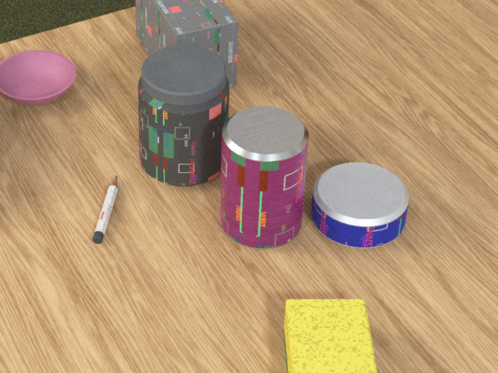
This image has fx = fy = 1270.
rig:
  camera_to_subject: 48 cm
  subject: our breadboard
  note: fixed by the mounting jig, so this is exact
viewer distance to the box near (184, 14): 128.6 cm.
